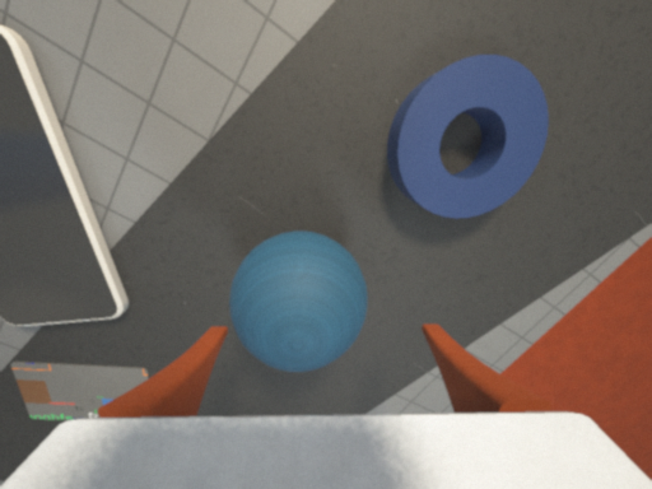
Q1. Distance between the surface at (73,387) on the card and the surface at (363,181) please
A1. Around 24 cm.

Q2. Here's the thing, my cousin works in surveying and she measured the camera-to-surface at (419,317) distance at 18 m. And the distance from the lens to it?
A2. About 18 cm, going by the photo. Is 18 m a typo?

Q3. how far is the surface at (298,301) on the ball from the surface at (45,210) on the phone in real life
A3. Around 14 cm.

